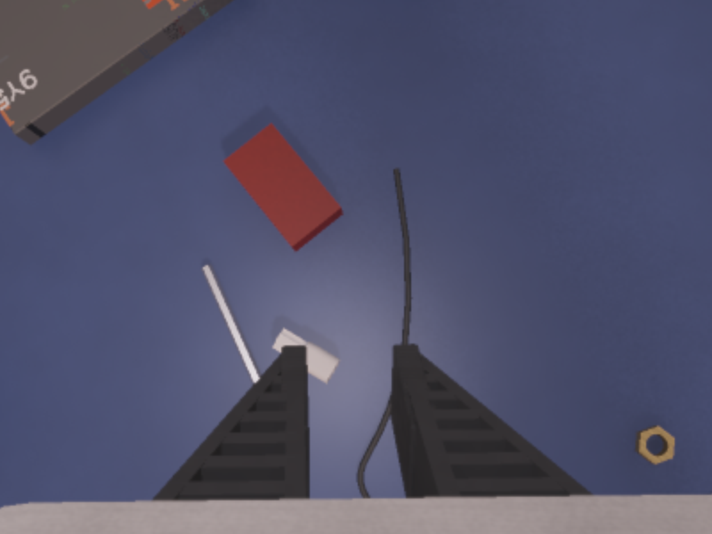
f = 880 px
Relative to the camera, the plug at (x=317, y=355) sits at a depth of 45 cm.
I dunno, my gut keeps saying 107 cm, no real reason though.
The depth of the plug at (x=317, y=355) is 45 cm.
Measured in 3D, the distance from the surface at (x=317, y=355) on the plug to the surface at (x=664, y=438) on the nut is 18 cm.
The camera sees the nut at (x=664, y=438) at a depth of 45 cm.
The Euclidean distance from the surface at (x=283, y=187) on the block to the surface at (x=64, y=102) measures 13 cm.
